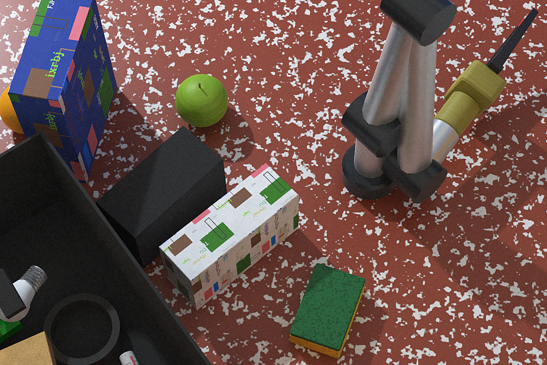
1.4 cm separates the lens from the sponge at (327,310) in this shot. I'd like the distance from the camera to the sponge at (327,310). 1.4 cm can't be right. It looks like about 1.45 meters.
